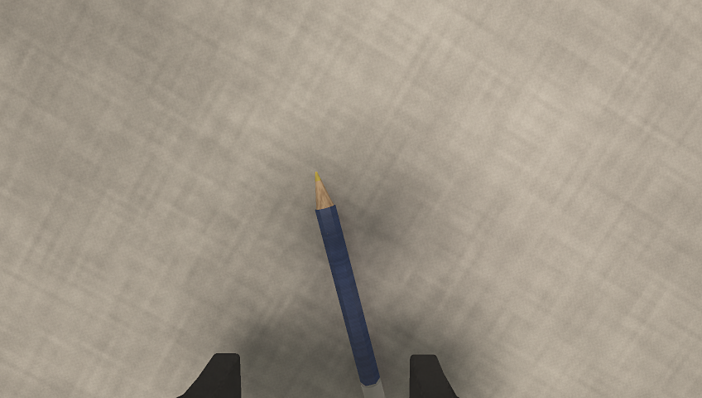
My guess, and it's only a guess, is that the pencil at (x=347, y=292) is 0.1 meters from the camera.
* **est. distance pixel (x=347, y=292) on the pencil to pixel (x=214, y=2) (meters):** 0.15
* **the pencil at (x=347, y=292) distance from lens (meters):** 0.18
